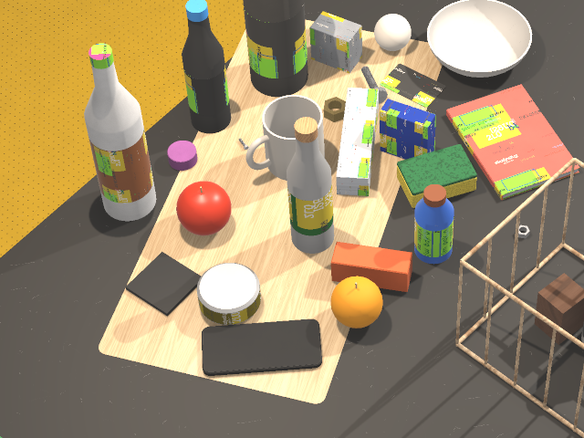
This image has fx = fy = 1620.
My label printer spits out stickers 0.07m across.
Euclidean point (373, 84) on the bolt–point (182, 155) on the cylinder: 0.31m.
